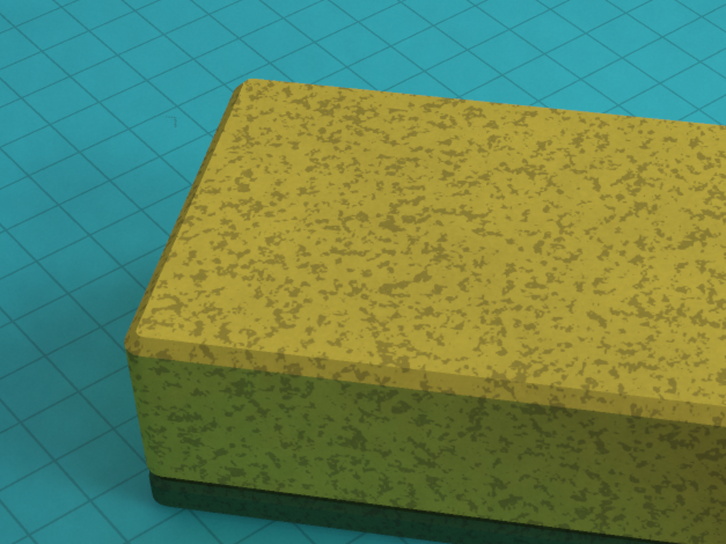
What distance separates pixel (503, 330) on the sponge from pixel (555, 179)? Taking depth into account, pixel (503, 330) on the sponge and pixel (555, 179) are 3.5 cm apart.
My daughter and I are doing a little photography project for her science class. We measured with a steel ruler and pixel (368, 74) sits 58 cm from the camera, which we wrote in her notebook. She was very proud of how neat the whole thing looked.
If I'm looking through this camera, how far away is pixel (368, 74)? Seen from the camera, pixel (368, 74) lies at a depth of 58 cm.
